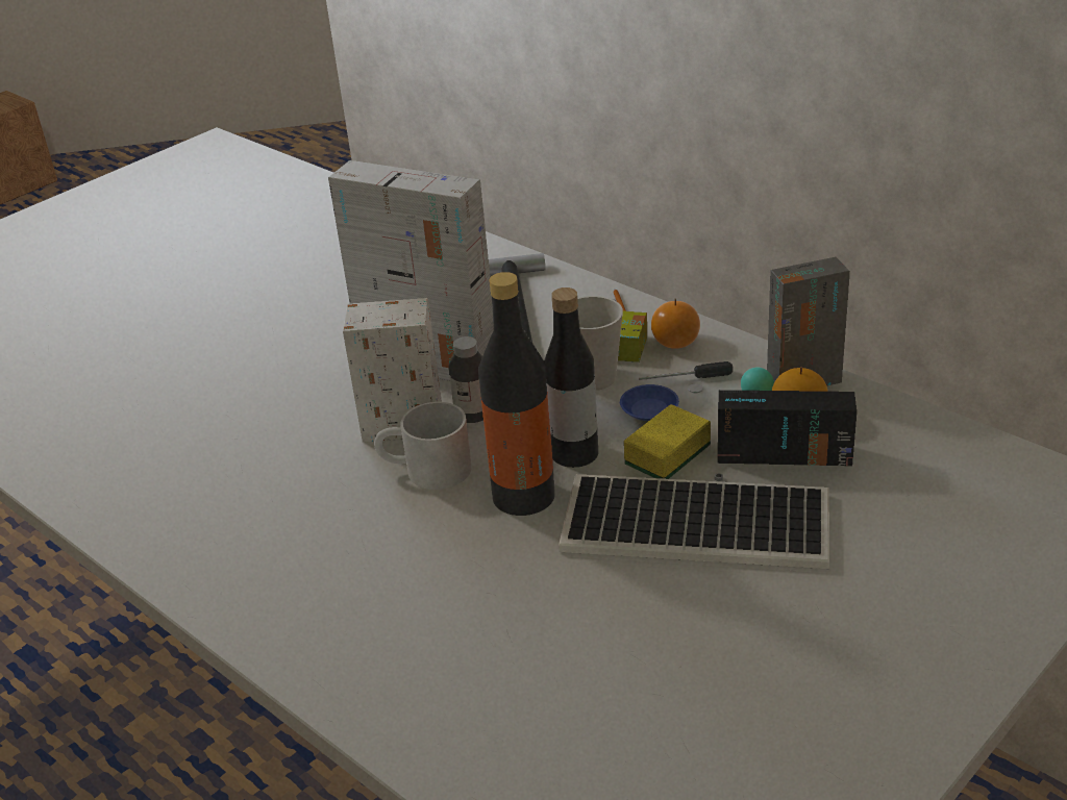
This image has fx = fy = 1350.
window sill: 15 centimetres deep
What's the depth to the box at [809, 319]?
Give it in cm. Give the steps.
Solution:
True size ≈ 14.2 cm
Edges: (806, 368), (810, 262)
Apparent size = √((810 - 806)² + (368 - 262)²) = 106 px
Depth = focal length × true size / apparent size = 1350 × 14.2 / 106 = 180.8 cm
